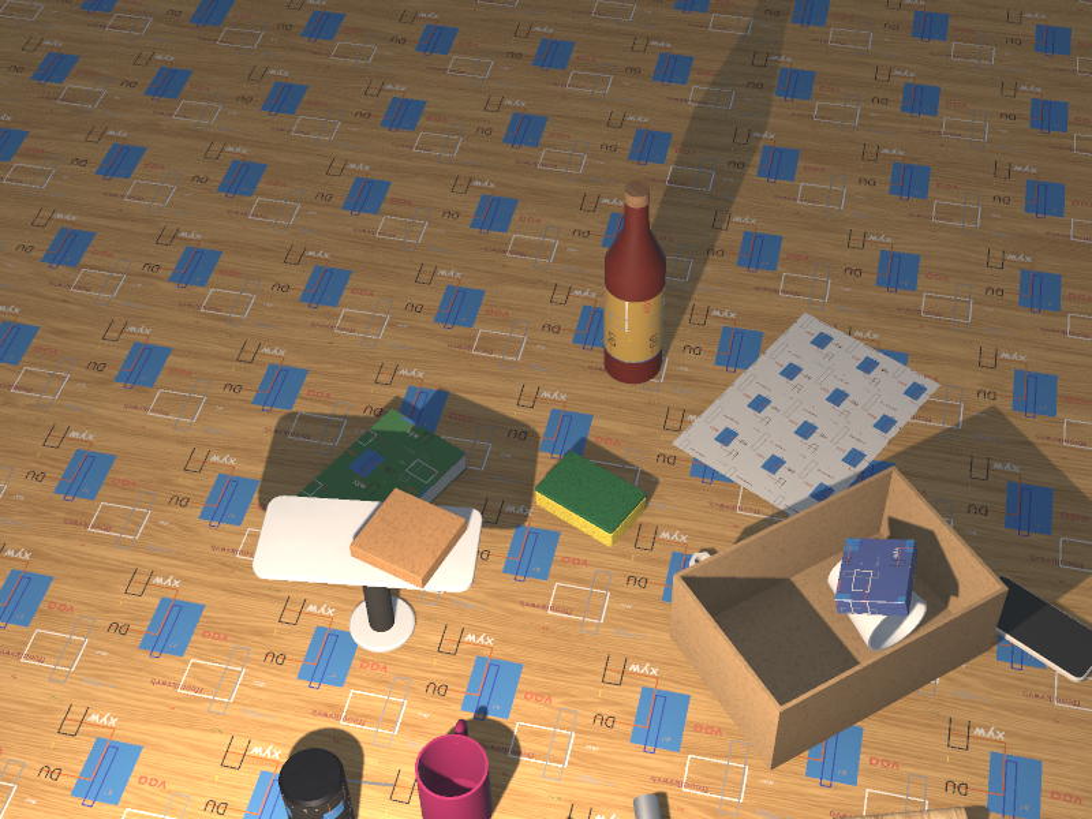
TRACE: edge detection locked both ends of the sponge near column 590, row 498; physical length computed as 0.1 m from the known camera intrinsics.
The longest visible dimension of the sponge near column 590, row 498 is 0.1 m.
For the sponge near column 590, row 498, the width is 0.07 m.
